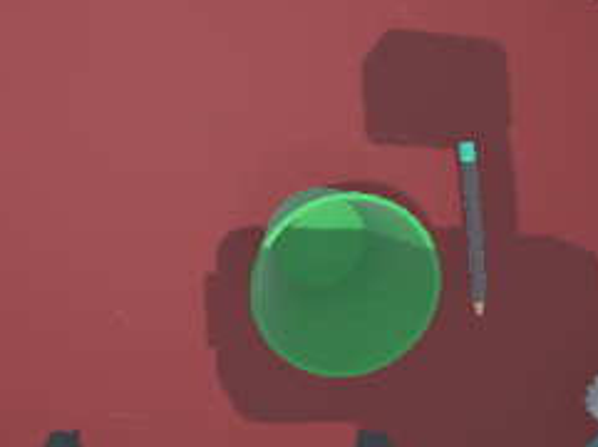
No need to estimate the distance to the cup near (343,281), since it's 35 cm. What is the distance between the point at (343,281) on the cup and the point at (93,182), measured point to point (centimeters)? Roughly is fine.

16 cm

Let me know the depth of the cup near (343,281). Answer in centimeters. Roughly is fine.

35 cm

